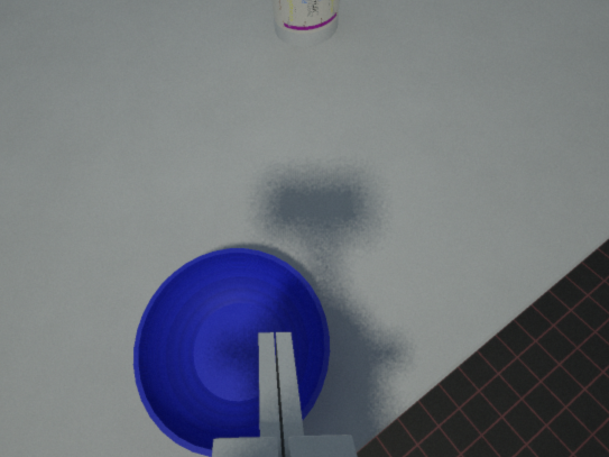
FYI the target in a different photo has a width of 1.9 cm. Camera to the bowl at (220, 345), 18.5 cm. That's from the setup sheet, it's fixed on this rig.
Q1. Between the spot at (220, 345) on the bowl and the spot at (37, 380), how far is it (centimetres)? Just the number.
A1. 9.2

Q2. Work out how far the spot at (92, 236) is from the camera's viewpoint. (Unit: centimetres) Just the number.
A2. 21.4

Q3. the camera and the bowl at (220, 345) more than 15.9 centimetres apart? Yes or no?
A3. yes

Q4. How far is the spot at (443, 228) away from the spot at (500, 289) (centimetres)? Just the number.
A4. 3.9

